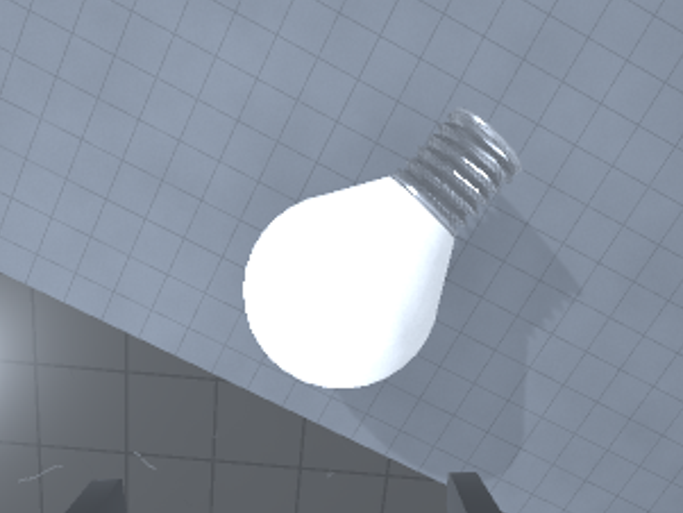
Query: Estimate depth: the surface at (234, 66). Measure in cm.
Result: 16.6 centimeters.
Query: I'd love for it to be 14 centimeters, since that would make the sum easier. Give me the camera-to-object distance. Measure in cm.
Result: 16.6 centimeters.
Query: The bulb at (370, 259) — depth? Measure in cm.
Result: 12.5 centimeters.
